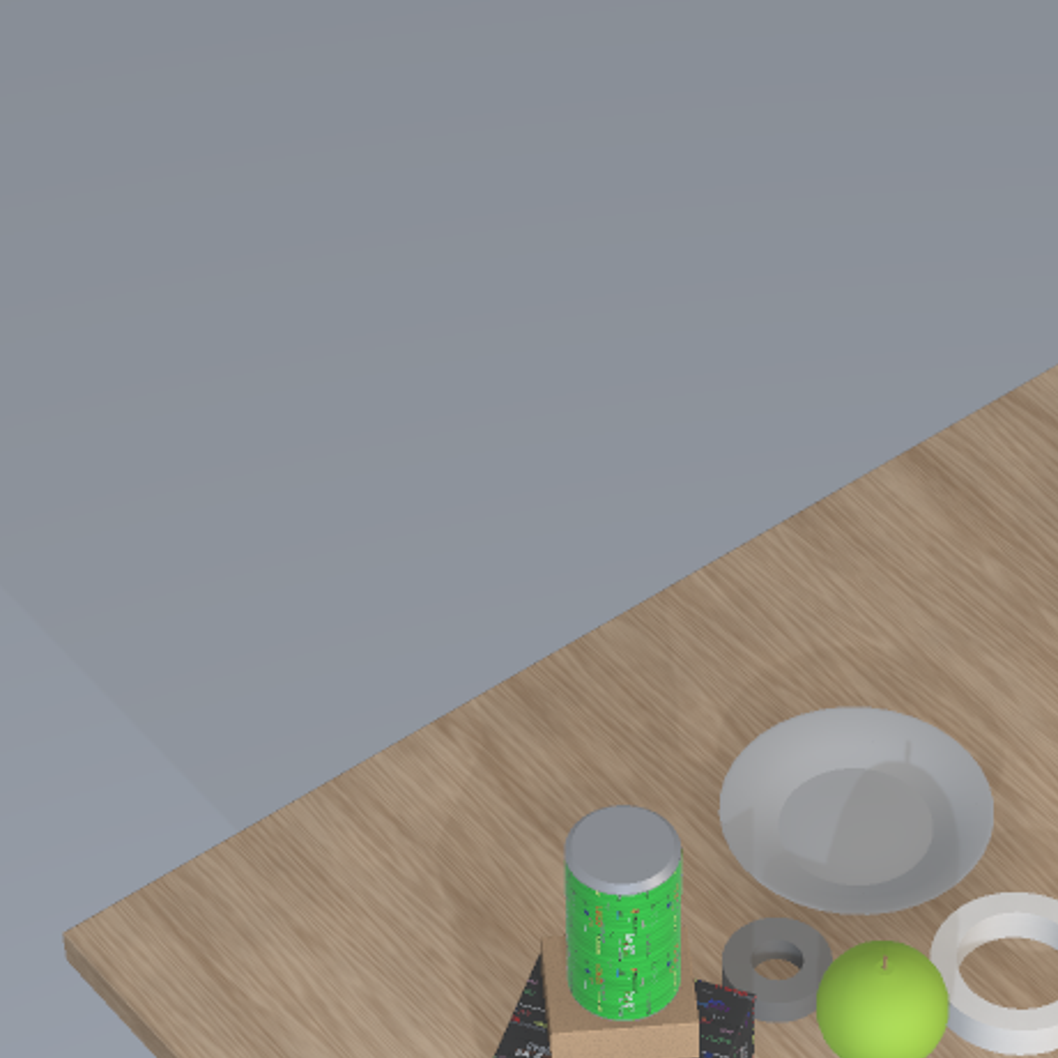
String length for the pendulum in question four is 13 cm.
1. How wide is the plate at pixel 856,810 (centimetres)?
17
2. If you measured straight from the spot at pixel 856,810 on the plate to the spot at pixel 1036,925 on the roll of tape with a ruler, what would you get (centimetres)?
15
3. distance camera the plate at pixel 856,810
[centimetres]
303
